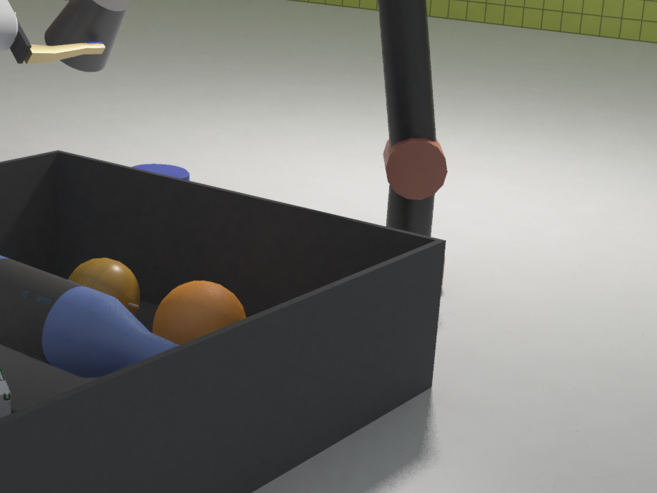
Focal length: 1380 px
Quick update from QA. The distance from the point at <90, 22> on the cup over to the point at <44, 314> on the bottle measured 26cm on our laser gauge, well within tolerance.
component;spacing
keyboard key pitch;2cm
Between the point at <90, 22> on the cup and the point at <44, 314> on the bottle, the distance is 26cm.
